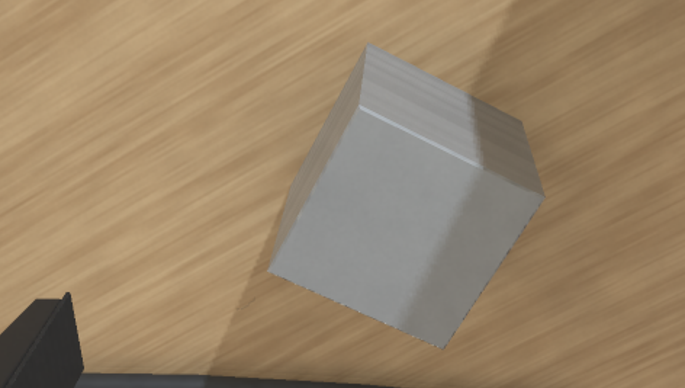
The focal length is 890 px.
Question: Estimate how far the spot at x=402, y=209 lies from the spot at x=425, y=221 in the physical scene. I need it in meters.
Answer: ~0.004 m.

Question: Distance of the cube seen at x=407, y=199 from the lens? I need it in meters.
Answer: ~0.123 m.

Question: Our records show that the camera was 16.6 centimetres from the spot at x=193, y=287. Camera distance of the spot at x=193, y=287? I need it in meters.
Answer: 0.166 m.

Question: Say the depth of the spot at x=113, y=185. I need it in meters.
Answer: ~0.158 m.

